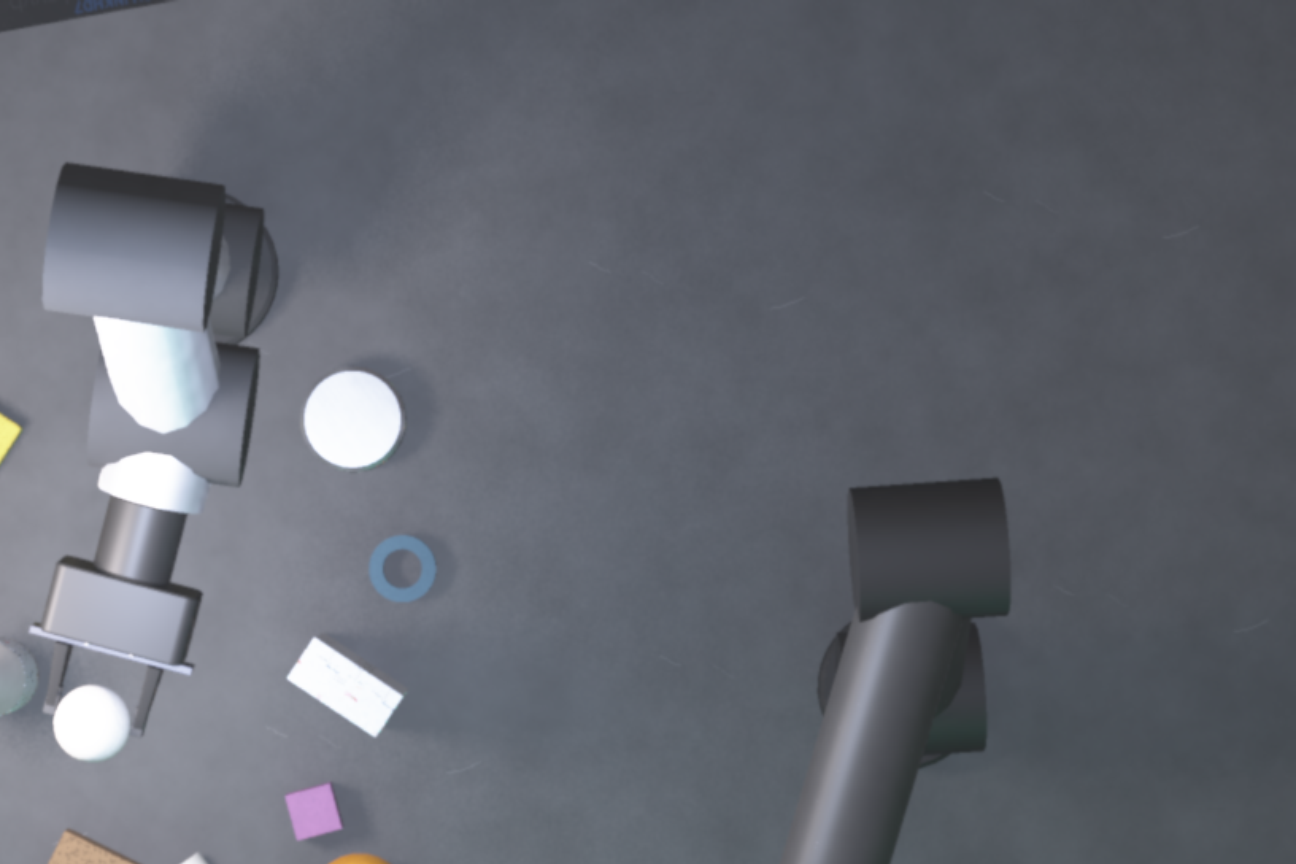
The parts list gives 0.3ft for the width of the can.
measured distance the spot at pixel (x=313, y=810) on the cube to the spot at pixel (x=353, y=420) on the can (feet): 1.1
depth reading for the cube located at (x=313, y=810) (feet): 14
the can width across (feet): 0.3
